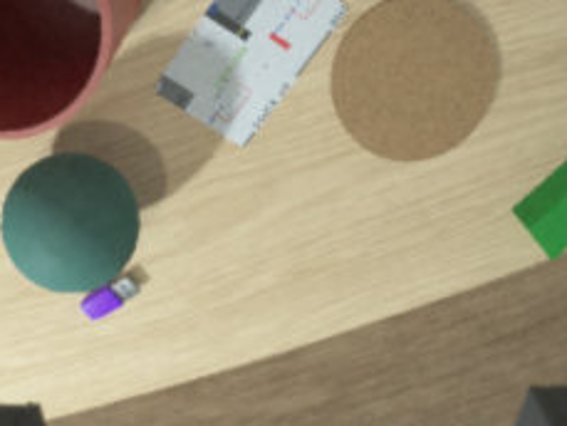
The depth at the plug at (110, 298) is 33.7 cm.
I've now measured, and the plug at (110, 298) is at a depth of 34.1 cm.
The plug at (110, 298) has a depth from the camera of 34.1 cm.
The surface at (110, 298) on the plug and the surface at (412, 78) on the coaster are 20 cm apart.
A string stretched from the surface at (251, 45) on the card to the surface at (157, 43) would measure 4.5 cm.
